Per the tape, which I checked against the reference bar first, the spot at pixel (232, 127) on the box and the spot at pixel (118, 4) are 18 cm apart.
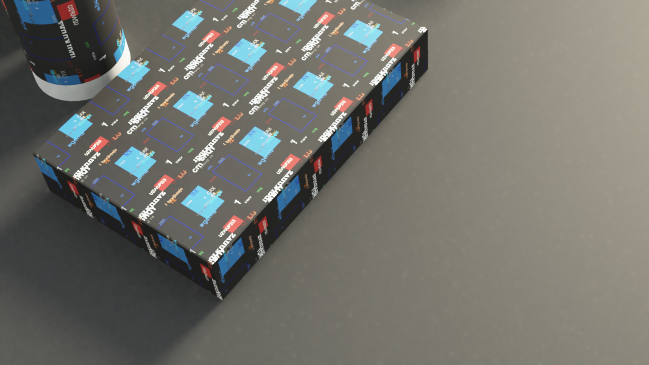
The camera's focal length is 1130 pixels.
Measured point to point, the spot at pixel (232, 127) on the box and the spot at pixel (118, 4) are 18 cm apart.
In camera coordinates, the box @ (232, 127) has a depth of 66 cm.
